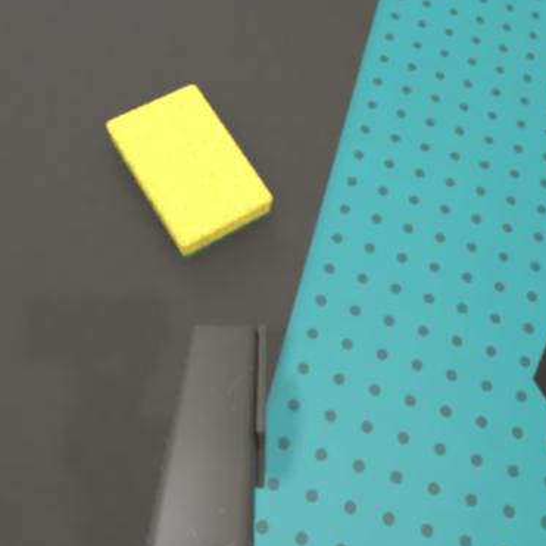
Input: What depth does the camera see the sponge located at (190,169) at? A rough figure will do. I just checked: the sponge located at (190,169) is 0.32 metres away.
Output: No need to estimate: it's 0.32 metres.
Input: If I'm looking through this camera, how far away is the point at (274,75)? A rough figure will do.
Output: It's 0.38 metres away.
